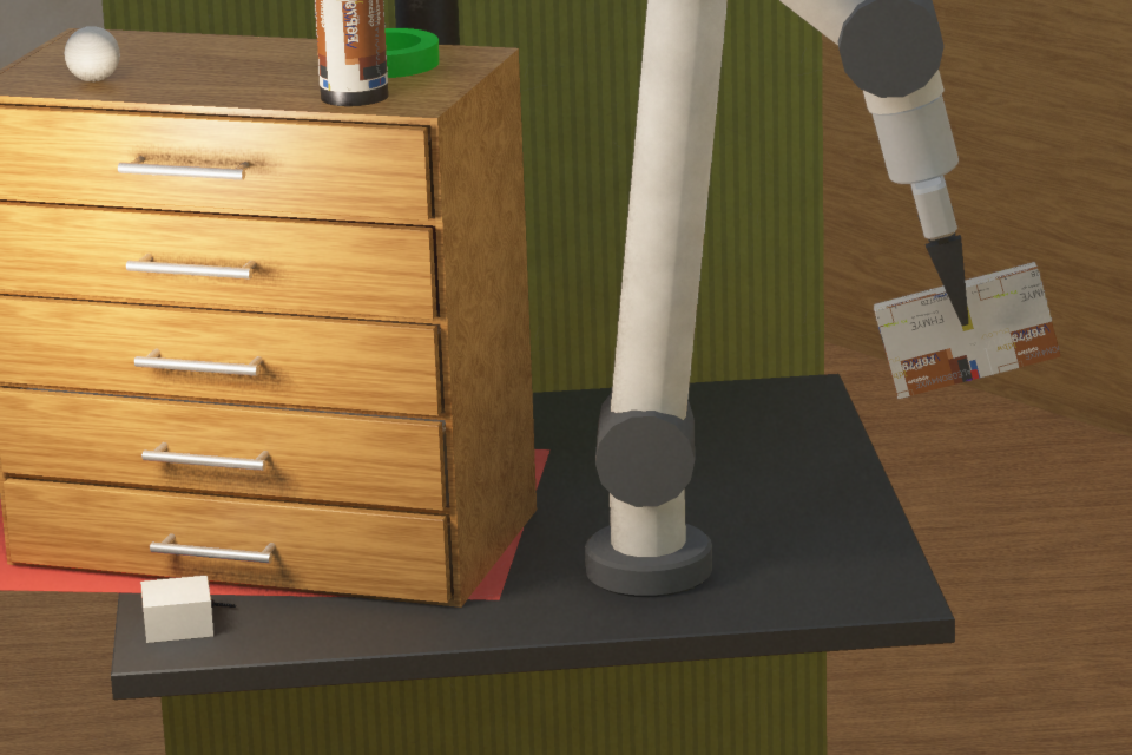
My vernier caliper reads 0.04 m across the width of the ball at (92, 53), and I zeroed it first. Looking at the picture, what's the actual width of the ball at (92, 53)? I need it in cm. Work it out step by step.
Real span ~ 4.0 cm (as stated)
So the width is 4.0 cm.
